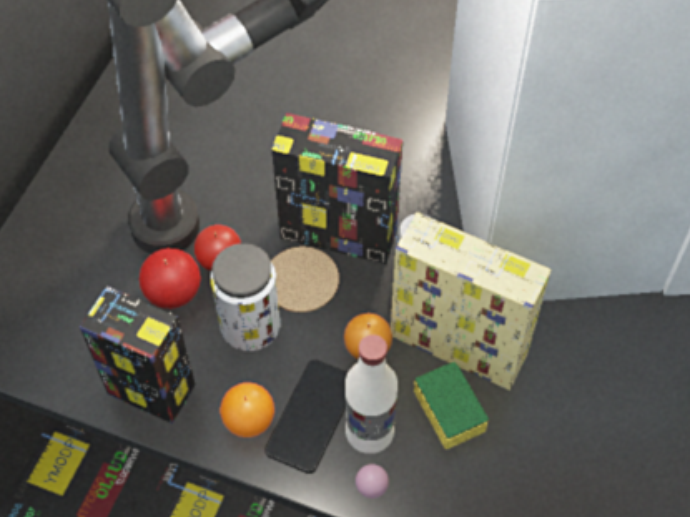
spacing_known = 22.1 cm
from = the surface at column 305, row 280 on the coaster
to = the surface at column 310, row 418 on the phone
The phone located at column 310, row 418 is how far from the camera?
158.9 cm.
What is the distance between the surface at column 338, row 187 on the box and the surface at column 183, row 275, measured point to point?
Straight line: 25.4 cm.
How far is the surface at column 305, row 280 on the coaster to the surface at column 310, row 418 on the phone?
I get 22.1 cm.
